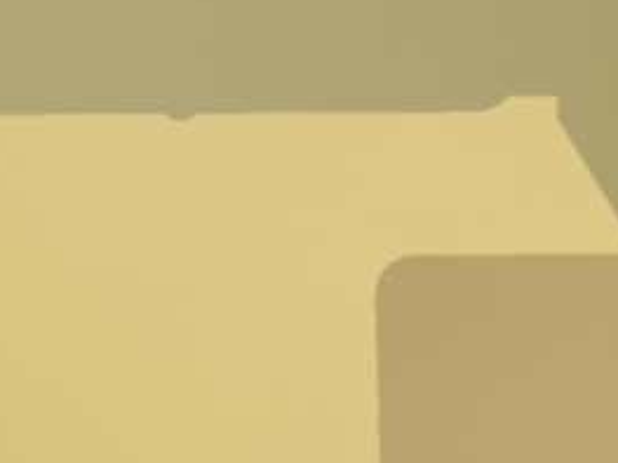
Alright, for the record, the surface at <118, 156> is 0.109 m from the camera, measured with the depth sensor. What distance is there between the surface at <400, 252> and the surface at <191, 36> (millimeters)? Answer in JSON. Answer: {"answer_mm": 30}
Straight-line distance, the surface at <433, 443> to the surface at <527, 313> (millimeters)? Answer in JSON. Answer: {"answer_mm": 17}
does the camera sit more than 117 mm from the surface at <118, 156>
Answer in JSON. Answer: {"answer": false}
